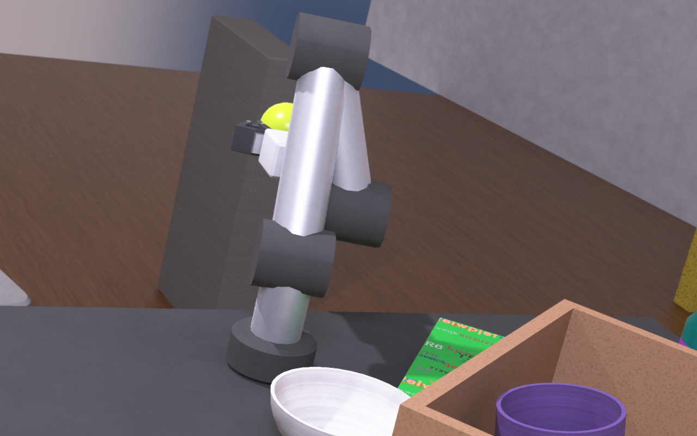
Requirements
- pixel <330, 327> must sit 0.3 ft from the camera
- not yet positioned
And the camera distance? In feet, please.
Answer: 5.2 ft.
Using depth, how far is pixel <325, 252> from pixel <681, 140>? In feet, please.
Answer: 14 ft.
